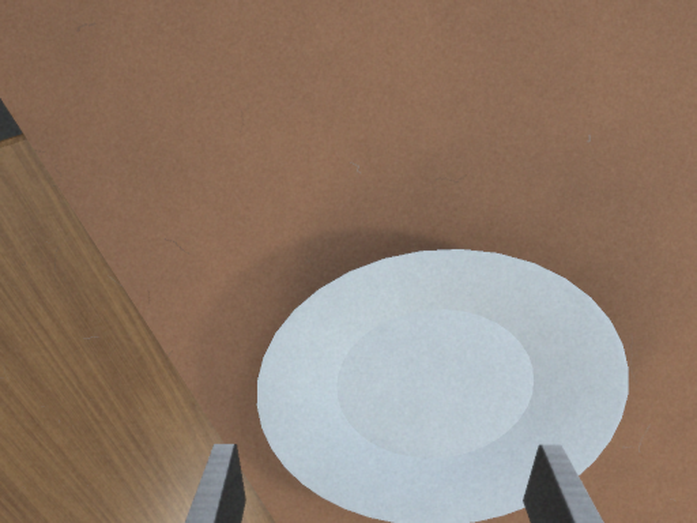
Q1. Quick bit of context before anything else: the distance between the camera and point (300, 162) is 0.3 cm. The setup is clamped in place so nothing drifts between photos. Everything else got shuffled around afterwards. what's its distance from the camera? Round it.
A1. That 0.3 cm doesn't fit this picture. I'd estimate 19 cm.

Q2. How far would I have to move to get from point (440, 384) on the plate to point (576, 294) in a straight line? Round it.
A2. 8 cm

